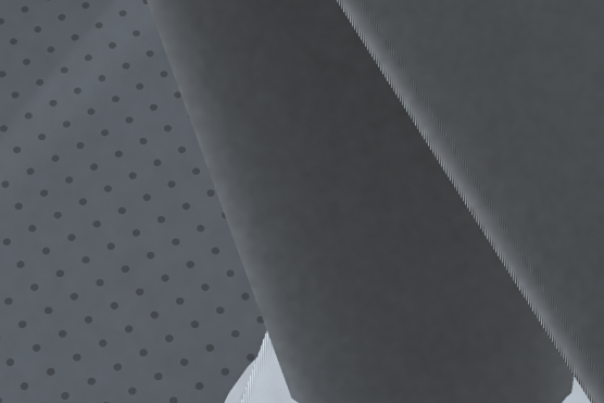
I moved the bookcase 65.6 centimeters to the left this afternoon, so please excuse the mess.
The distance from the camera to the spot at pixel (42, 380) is 58.4 centimeters.
